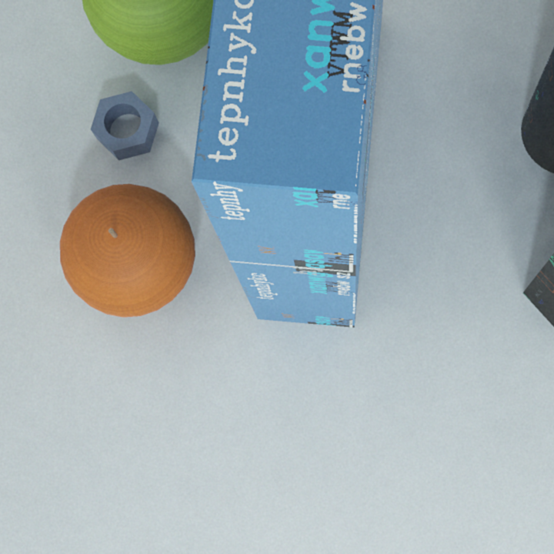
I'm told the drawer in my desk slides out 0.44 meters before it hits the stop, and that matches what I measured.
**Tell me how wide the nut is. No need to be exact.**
Roughly 0.04 meters.

